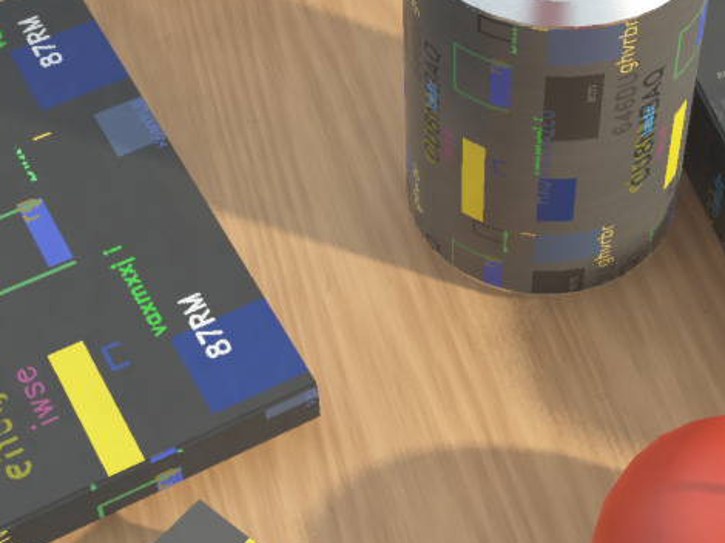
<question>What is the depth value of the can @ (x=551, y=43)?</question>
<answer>~409mm</answer>
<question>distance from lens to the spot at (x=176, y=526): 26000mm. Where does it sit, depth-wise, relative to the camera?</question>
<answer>I think there's been a mix-up: it looks like 436mm, not 26000mm.</answer>
